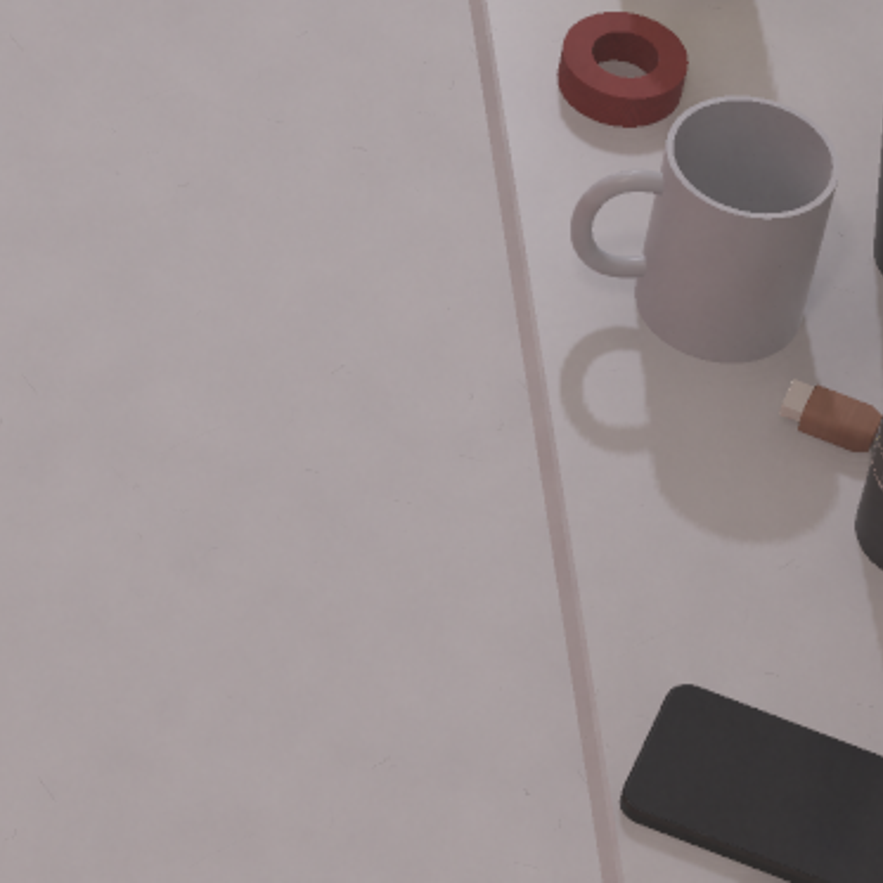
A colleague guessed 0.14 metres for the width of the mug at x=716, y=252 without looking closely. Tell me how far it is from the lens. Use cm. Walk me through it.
Real size ≈ 11.4 cm
Edges: (641, 313), (822, 132)
Size in the image = √((822 - 641)² + (313 - 132)²) = 256 px
Focal length ≈ 4360 px
Distance from the camera = focal length × real size / size in the image = 4360 × 11.4 / 256 = 194.2 cm
